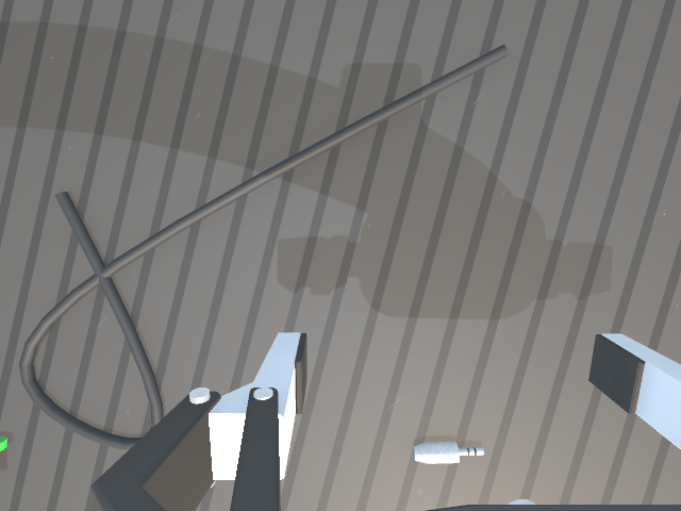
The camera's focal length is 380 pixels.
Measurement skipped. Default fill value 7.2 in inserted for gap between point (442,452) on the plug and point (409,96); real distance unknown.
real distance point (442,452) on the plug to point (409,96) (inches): 7.3
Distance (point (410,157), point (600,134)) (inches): 3.9
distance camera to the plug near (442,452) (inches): 7.9
